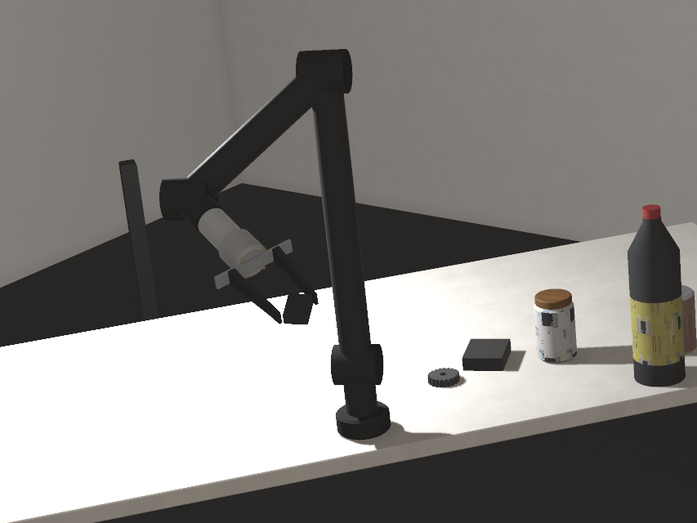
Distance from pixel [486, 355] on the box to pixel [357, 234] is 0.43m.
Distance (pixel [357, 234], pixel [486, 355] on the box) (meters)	0.43
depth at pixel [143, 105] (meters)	7.04
